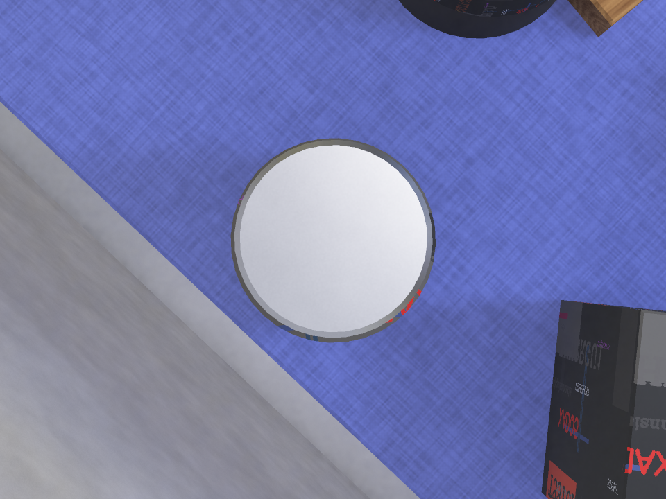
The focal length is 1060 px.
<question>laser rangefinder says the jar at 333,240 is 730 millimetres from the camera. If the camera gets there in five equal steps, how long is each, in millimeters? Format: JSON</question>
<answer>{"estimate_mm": 146}</answer>
